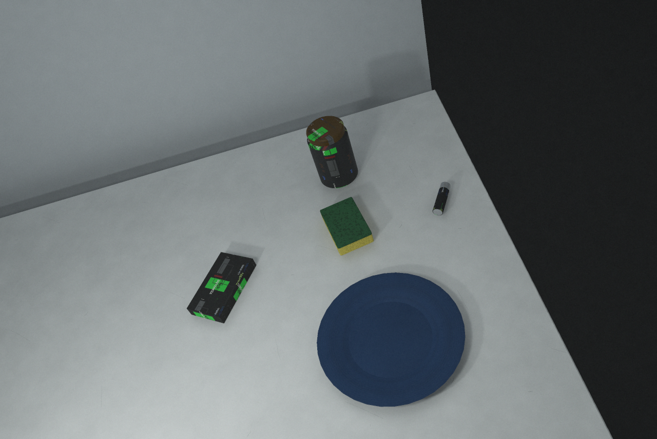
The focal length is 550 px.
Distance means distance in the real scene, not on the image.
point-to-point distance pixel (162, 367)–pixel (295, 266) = 10.8 inches
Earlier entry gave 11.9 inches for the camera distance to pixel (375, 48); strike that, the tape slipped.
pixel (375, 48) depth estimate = 46.9 inches
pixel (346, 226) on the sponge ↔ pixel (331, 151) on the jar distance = 5.5 inches
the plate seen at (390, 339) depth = 32.5 inches
